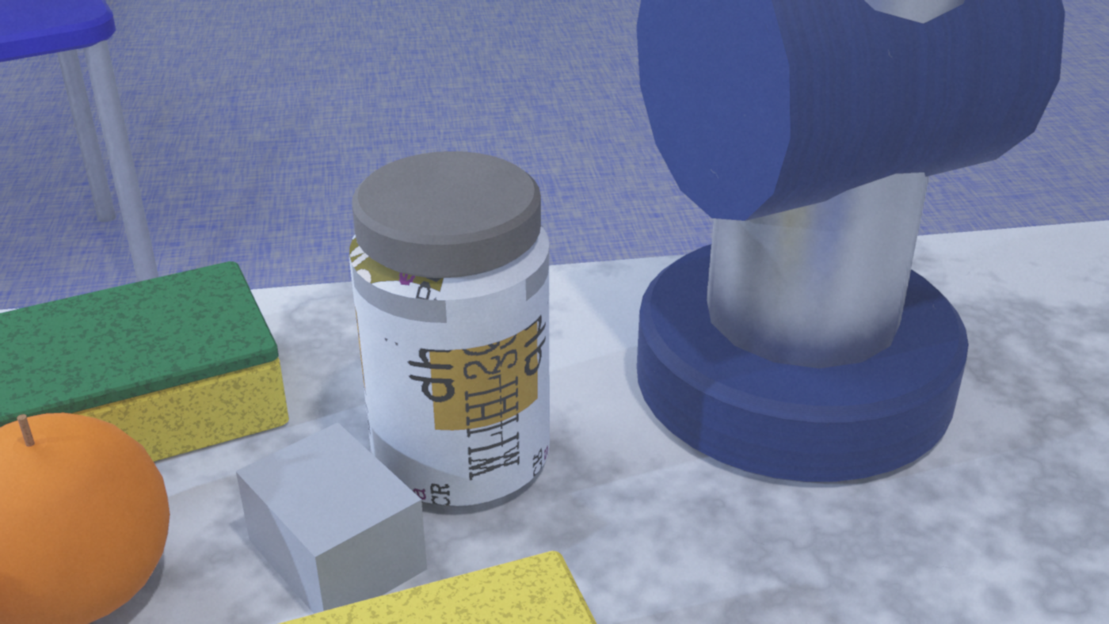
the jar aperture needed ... 6.2 cm
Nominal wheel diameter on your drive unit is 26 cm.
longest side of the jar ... 12 cm
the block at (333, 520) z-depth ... 36.9 cm
